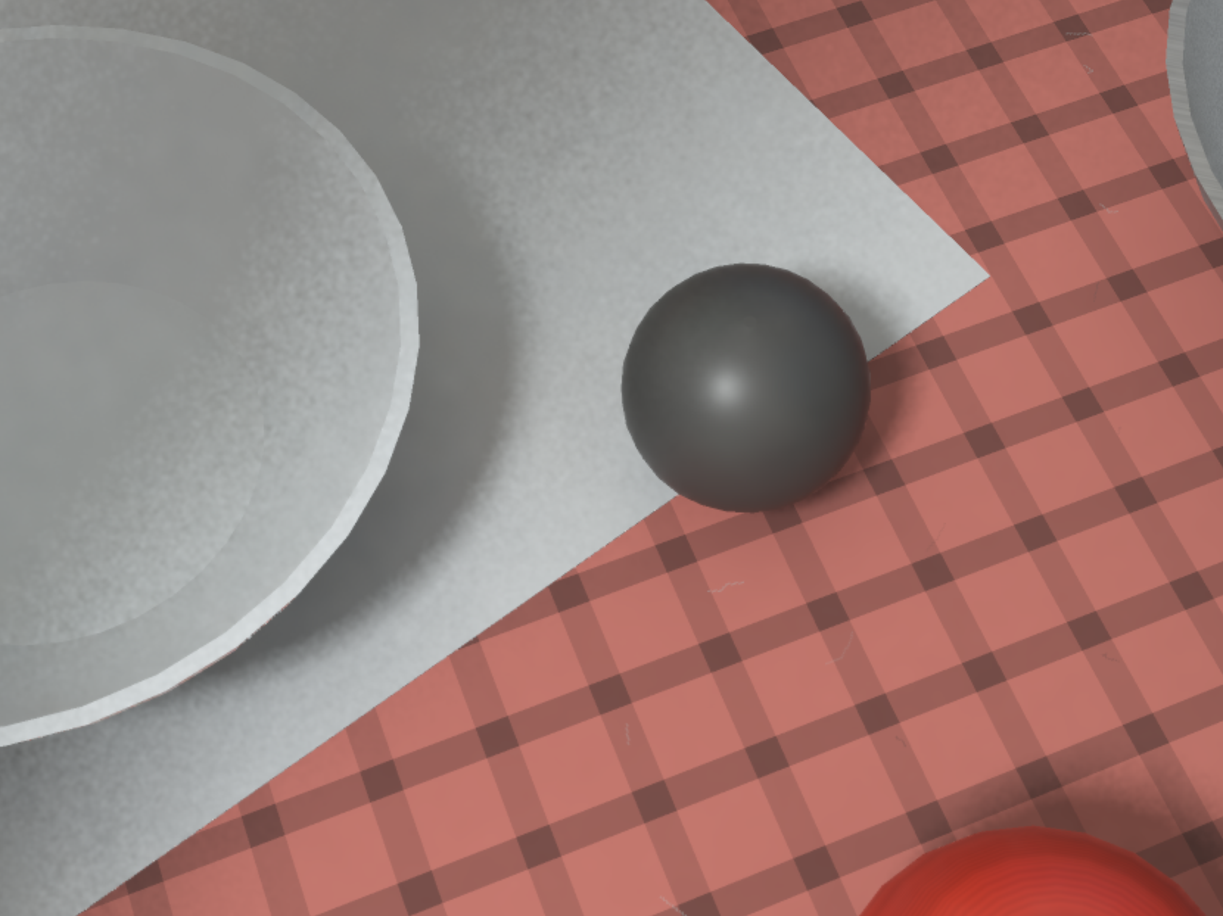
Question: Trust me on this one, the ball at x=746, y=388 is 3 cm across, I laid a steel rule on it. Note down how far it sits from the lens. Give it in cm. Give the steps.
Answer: Actual size = 3.0 cm (from the question)
Edges: (622, 388), (870, 388)
Size in pixels = 870 - 622 = 248 px
Focal length: about 1950 px
Depth = focal length * actual size / size in pixels = 1950 * 3.0 / 248 = 23.6 cm
